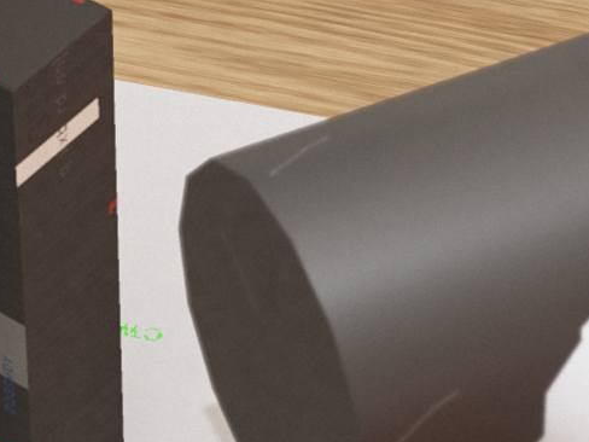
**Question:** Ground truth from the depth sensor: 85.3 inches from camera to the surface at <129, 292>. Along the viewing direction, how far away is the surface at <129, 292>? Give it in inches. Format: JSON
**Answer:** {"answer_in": 85.3}

